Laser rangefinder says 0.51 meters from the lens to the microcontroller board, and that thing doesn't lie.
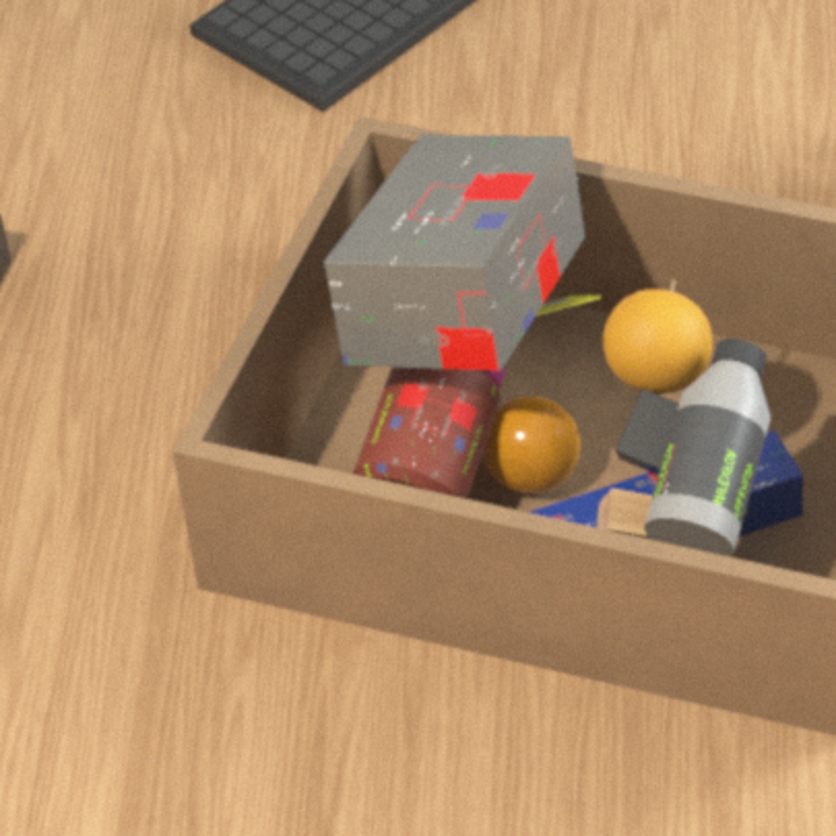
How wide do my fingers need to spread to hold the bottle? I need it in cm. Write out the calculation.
Distance ≈ 180.2 cm
Edge pixels: (670, 432), (758, 457)
Size in the image = sqrt((758 - 670)^2 + (457 - 432)^2) = 91 px
Focal length ≈ 3180 px
Physical size = distance * size in the image / focal length = 180.2 * 91 / 3180 = 5.2 cm
